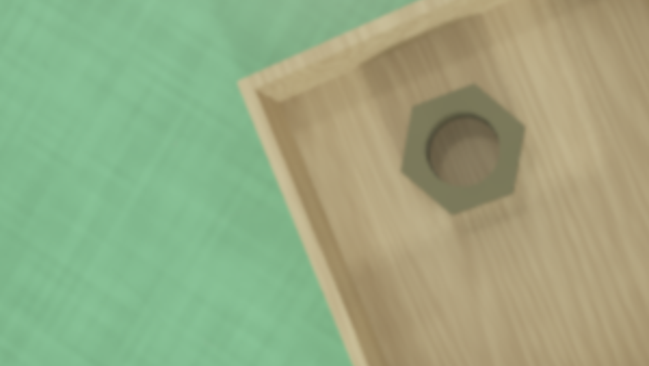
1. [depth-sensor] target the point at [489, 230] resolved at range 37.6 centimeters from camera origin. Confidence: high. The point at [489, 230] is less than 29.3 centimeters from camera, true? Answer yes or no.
no
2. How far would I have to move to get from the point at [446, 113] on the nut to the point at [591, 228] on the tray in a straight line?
7.1 centimeters
